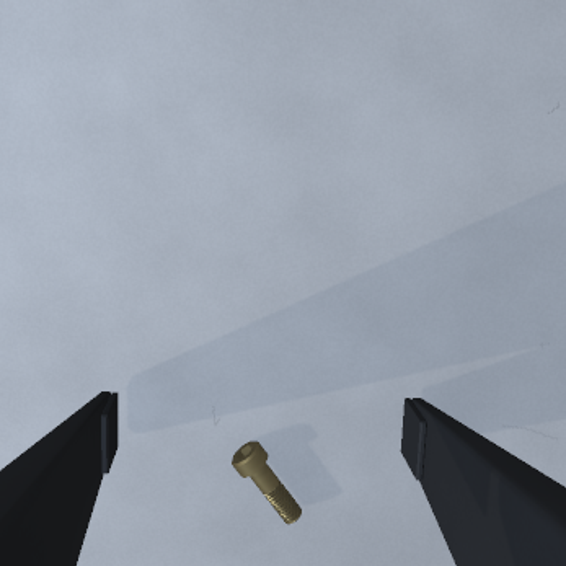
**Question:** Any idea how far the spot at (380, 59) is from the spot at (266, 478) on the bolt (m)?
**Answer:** 0.112

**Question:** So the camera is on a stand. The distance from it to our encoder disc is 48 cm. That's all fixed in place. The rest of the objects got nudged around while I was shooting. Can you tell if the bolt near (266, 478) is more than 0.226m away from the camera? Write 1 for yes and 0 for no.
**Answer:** 0

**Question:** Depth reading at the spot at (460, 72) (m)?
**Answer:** 0.153

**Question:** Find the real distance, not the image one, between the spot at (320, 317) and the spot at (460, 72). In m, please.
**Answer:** 0.071

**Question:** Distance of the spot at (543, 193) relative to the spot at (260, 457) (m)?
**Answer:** 0.101

